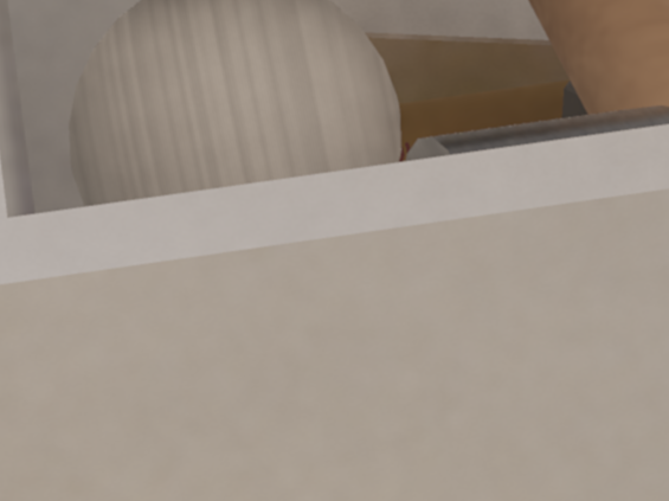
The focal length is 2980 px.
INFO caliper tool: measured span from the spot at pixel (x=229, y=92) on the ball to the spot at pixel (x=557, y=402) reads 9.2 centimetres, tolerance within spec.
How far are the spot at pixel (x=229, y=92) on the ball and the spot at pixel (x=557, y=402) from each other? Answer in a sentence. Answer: I get 9.2 centimetres.
